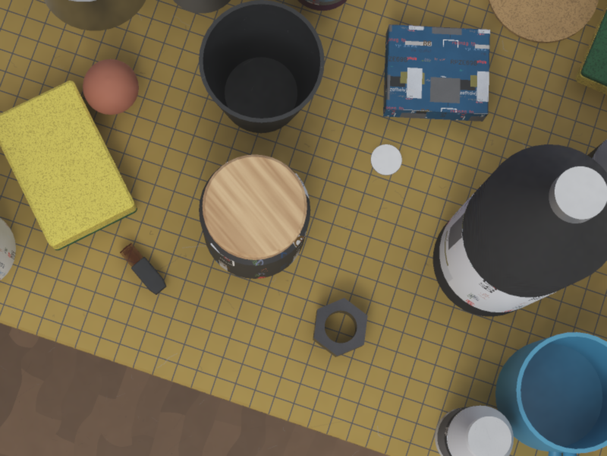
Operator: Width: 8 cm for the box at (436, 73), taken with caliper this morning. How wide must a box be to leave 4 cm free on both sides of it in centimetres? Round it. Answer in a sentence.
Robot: That comes to 16 cm.
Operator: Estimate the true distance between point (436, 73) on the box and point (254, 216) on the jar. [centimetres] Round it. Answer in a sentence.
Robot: The vector from point (436, 73) on the box to point (254, 216) on the jar has a length of 20 cm.
